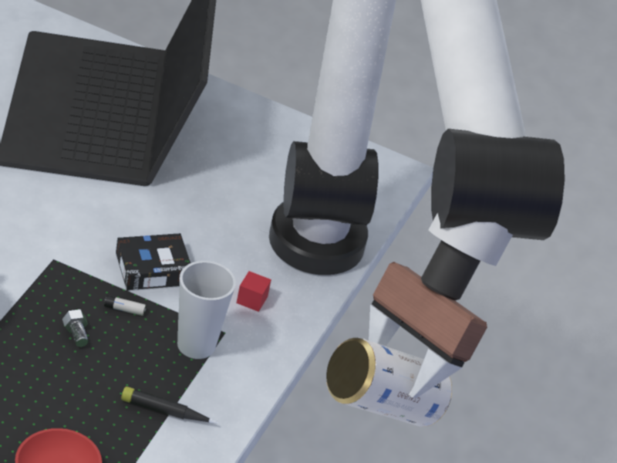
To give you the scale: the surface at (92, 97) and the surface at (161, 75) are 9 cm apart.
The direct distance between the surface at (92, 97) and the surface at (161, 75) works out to 9 cm.
